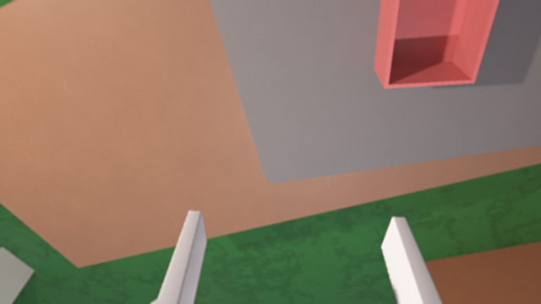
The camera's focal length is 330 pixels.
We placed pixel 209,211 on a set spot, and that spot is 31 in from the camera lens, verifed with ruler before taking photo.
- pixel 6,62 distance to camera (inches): 22.9
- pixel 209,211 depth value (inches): 31
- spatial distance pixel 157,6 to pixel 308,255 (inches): 75.4
